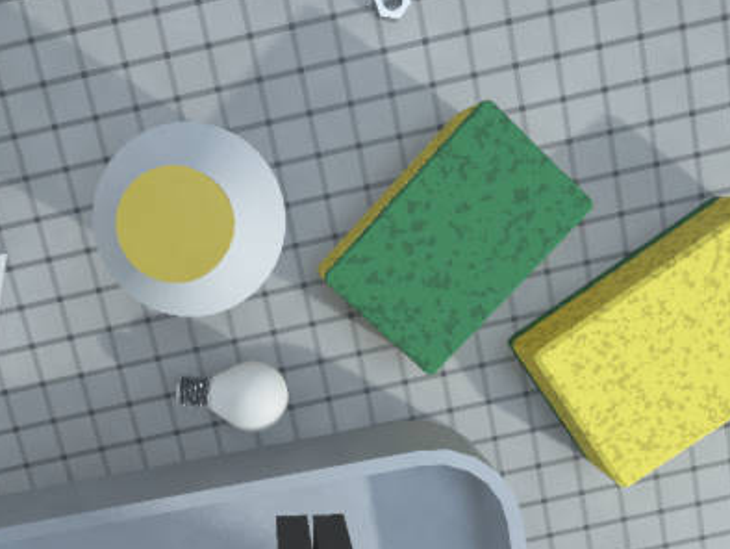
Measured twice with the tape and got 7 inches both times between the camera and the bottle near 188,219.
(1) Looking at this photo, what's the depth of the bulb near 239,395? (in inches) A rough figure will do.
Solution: 11 inches.
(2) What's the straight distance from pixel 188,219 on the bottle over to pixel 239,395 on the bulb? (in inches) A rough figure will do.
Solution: 5 inches.
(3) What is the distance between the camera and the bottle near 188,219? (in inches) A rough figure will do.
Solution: 7 inches.
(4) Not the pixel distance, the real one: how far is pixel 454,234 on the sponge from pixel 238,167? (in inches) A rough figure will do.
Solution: 4 inches.
